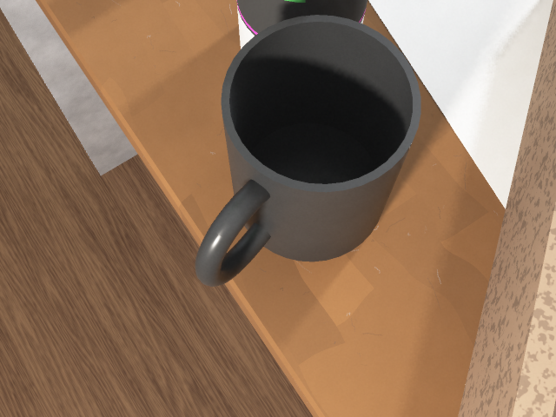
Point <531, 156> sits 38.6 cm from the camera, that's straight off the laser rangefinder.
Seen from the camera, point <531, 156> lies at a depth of 38.6 cm.
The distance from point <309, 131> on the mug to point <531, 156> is 12.7 cm.
